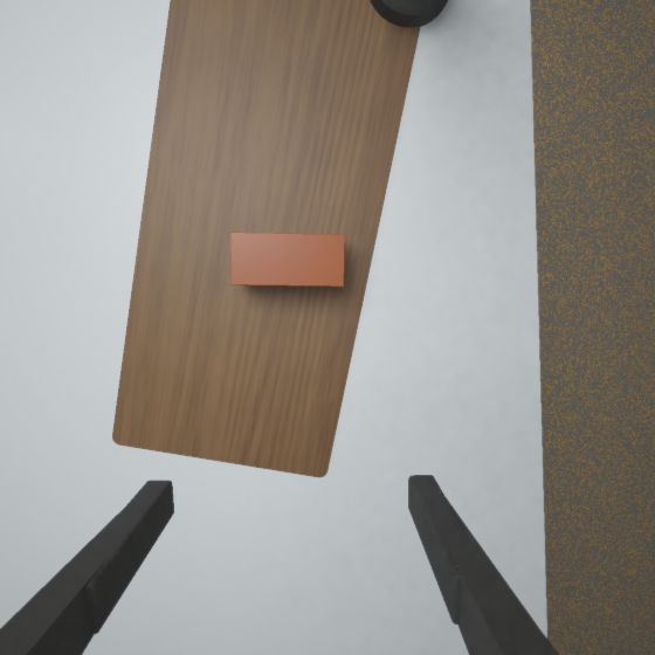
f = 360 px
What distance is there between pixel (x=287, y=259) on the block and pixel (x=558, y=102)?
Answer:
Somewhere around 123.4 centimeters.
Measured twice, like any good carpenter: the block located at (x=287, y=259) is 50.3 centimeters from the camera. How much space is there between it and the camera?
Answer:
According to the information above, 50.3 centimeters.
